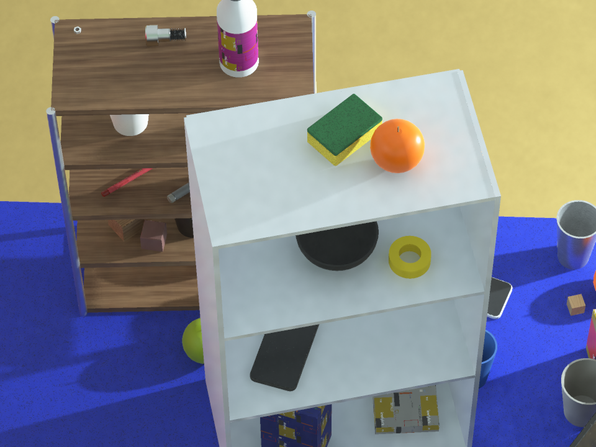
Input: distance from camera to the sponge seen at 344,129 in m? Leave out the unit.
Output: 3.16
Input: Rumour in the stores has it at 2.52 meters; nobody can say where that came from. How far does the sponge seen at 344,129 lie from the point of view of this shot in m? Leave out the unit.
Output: 3.16
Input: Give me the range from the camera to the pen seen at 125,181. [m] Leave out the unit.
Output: 3.68
